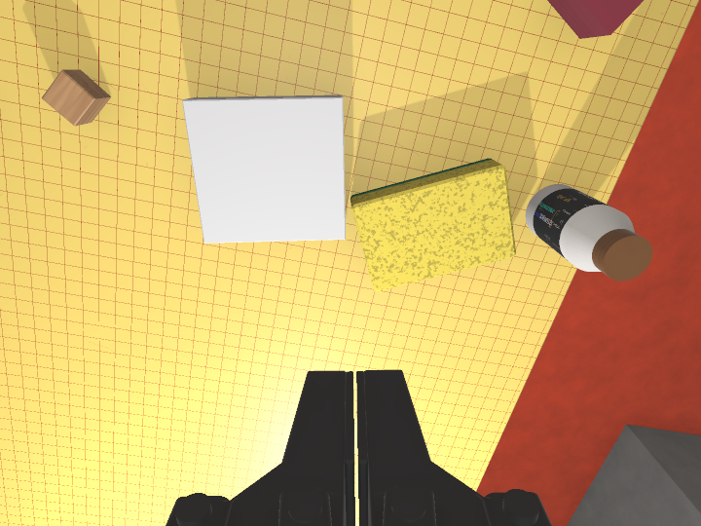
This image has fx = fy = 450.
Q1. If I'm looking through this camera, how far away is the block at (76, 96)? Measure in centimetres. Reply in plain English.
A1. The camera is separated from the block at (76, 96) by 29.2 centimeters.

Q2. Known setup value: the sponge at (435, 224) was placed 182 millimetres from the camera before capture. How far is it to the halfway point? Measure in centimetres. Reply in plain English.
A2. It works out to 9.1 centimeters.

